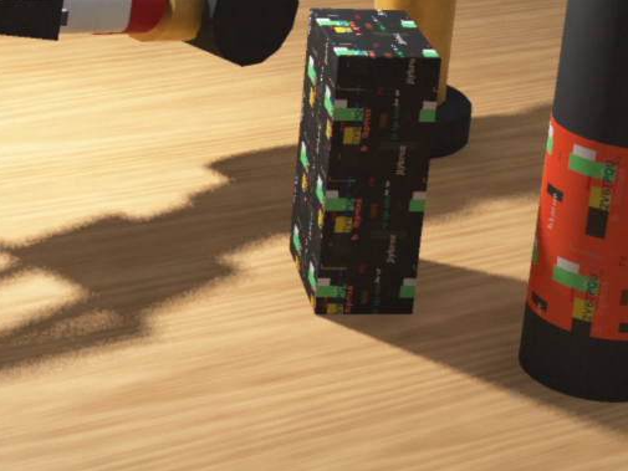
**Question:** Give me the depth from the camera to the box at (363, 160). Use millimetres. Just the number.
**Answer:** 1102

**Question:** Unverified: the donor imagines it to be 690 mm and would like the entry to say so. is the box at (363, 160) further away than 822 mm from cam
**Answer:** Yes.

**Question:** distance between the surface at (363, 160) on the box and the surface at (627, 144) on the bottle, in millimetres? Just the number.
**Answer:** 170

